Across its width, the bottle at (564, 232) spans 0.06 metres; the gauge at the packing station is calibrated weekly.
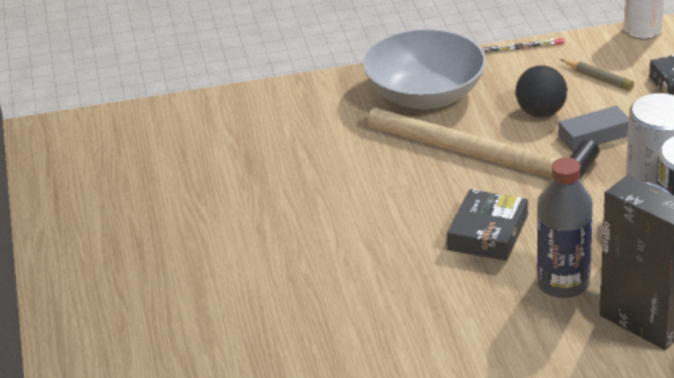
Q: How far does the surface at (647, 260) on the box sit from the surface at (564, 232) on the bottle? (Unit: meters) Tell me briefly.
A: Straight line: 0.11 metres.
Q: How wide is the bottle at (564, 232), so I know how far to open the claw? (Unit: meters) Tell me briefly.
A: You said it's 0.06 metres.
